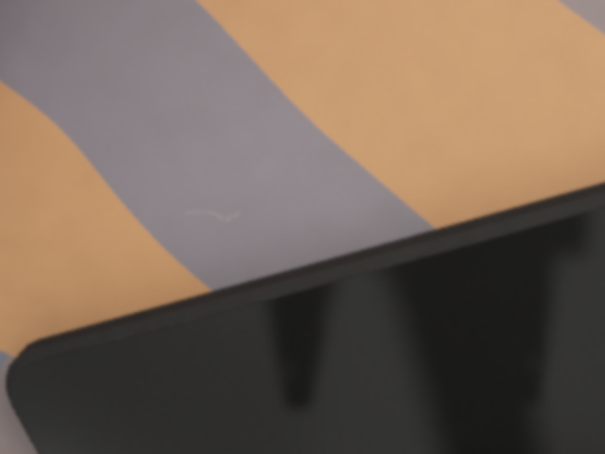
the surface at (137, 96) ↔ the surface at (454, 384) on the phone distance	76 millimetres
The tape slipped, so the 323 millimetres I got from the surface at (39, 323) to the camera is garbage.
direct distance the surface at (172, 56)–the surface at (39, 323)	61 millimetres
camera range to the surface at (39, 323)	149 millimetres
